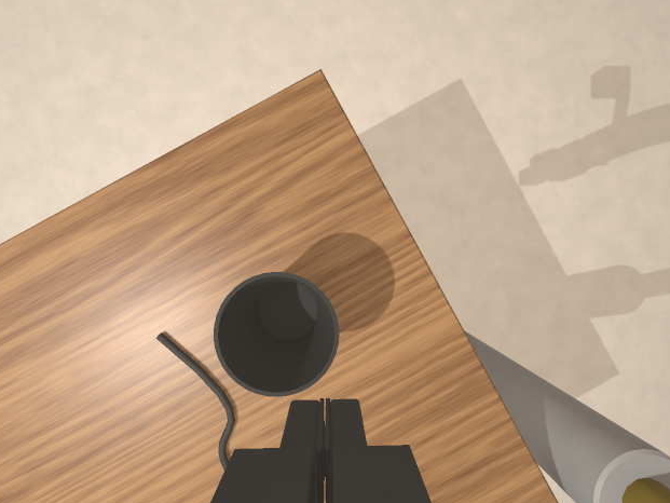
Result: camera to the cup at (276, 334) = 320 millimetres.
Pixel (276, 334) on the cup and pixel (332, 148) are 172 millimetres apart.
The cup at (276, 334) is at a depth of 320 millimetres.
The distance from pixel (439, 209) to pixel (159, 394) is 893 millimetres.
